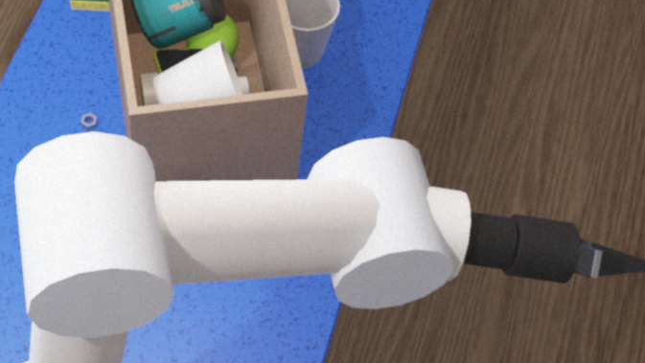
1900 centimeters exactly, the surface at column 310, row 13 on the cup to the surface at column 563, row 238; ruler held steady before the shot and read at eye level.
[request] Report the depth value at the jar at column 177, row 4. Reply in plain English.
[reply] About 152.1 centimeters.
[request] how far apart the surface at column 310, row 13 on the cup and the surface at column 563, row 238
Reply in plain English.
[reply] Roughly 68 centimeters. The 1900 centimeters figure must have the wrong number or unit.
